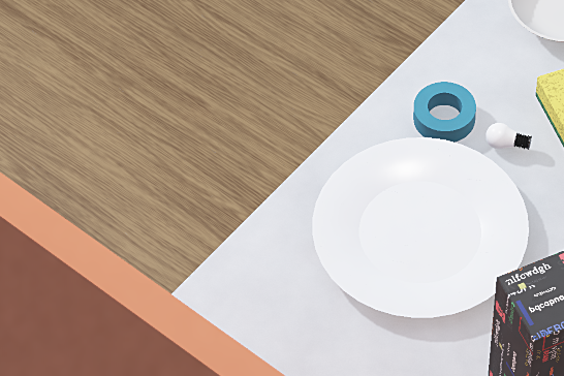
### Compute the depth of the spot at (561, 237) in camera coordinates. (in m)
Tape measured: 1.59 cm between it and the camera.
1.59 cm can't be right. It looks like about 1.59 metres.

